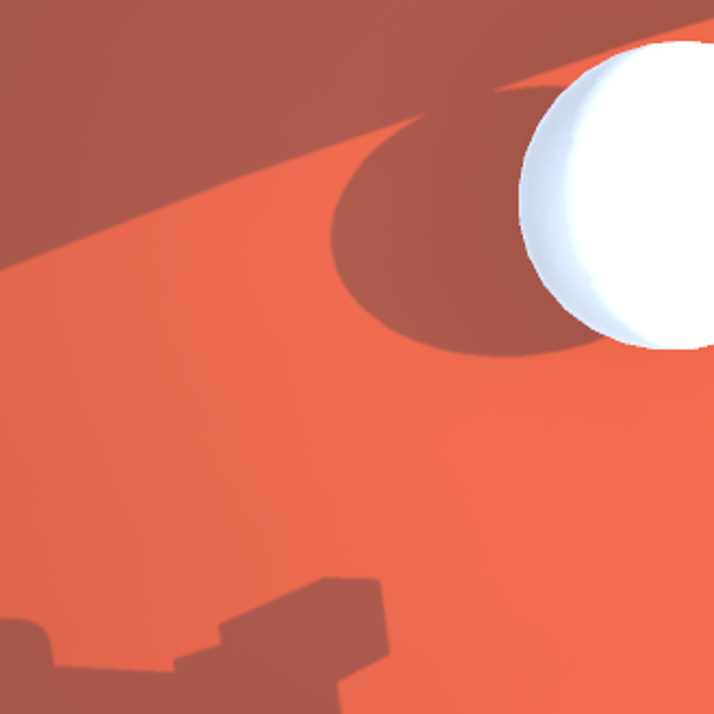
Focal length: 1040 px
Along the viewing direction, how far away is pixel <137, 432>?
22 centimetres.
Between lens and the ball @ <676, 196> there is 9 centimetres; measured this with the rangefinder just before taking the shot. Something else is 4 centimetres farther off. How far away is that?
13 centimetres.
